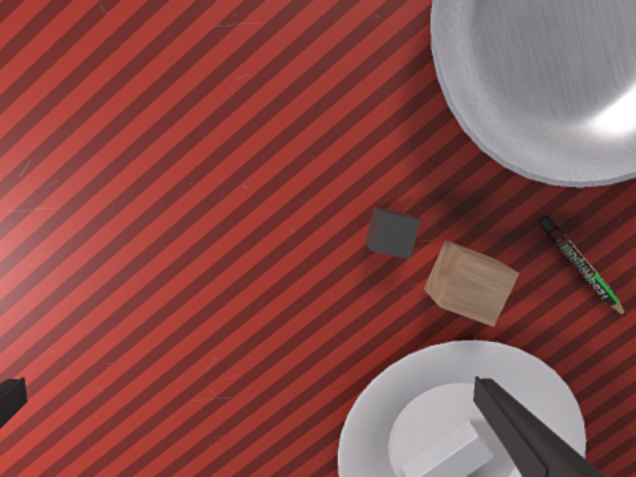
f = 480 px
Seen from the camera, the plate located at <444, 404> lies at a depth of 32.7 cm.
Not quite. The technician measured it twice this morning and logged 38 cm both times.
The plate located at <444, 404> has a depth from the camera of 38 cm.
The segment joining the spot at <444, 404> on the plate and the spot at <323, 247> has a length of 15.6 cm.
